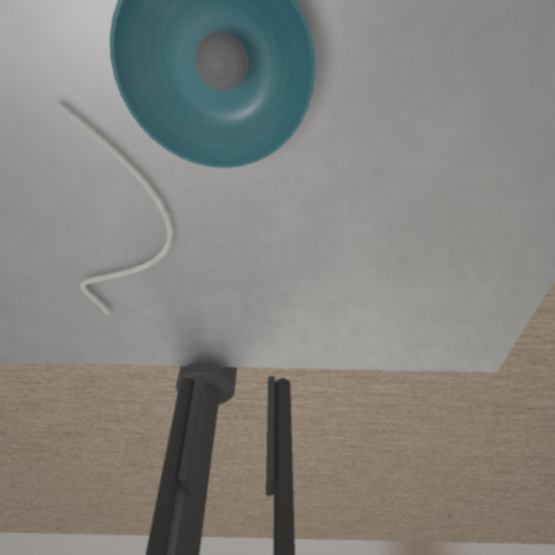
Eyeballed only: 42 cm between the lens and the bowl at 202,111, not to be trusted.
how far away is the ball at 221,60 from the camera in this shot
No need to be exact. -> Approximately 29 cm
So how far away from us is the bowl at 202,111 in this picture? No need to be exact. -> Approximately 35 cm
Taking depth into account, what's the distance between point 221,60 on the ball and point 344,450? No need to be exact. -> Approximately 281 cm
